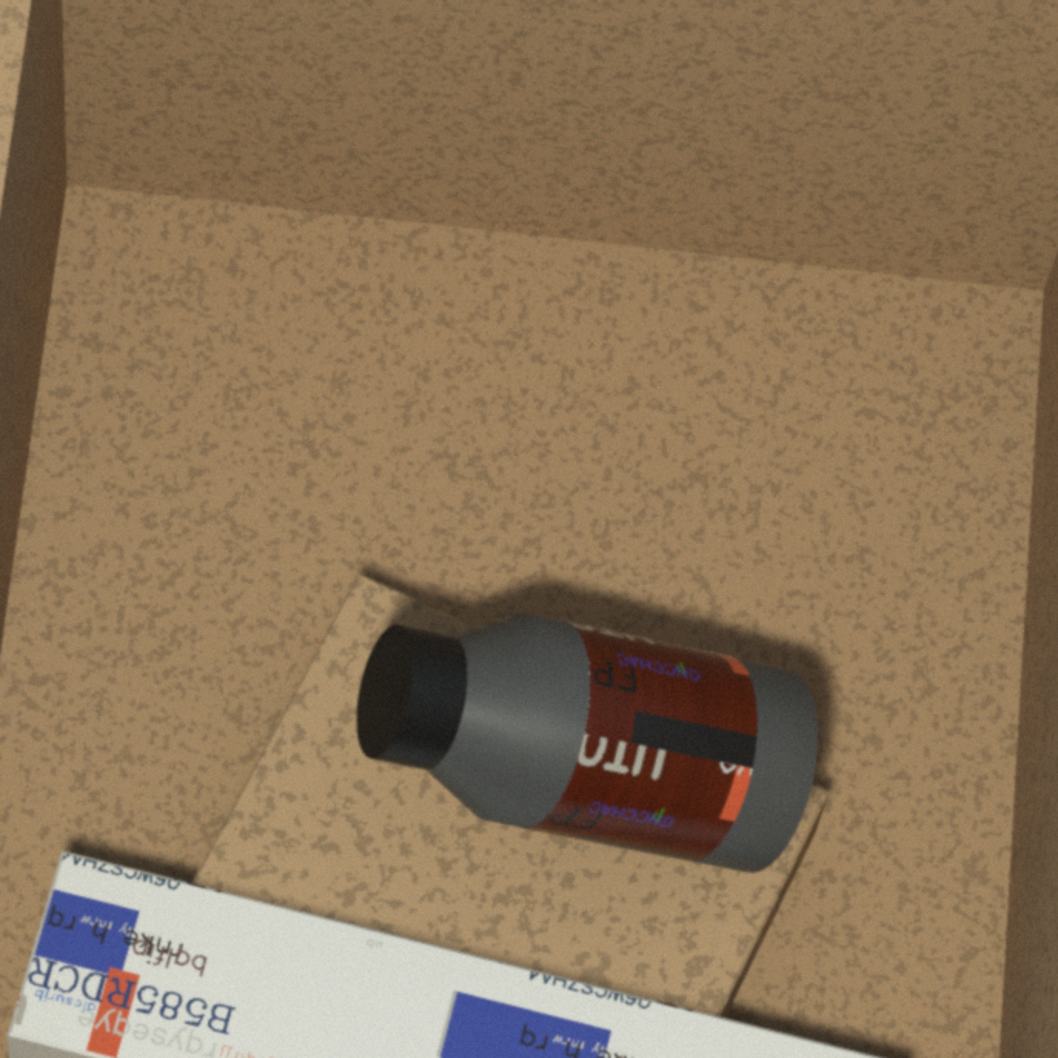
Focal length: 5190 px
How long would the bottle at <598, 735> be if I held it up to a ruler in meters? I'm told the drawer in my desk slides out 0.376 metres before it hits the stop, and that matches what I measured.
around 0.102 metres
